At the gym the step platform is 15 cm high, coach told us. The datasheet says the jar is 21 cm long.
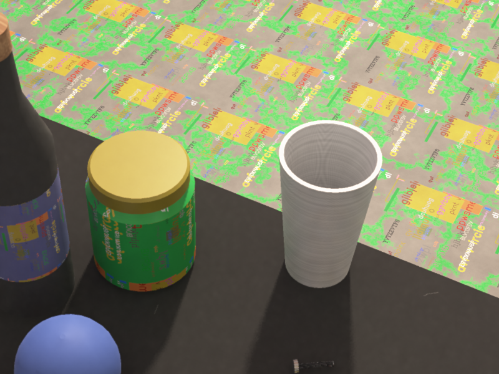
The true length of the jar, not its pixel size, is 21 cm.
